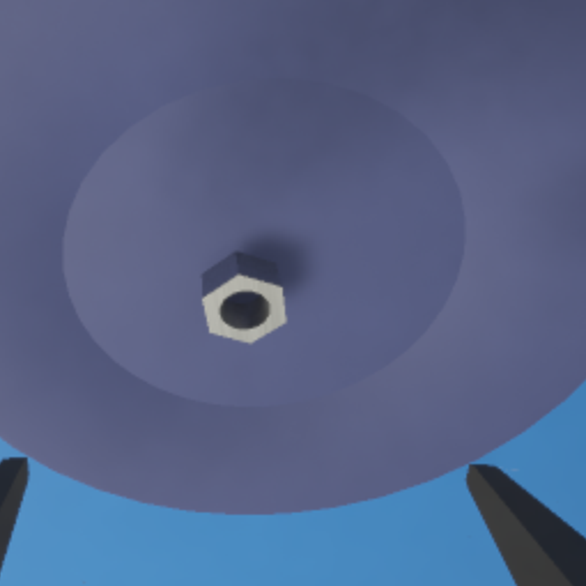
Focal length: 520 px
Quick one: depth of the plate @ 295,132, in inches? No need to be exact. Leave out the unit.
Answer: 4
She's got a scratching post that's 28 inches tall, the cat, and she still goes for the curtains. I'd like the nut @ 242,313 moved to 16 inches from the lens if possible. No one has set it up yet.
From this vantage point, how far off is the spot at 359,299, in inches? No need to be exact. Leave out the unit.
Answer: 6
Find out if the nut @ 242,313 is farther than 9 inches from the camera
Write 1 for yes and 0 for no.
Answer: 0
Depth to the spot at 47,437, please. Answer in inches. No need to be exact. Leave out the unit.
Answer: 6
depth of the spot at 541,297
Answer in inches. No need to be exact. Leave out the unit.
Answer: 6
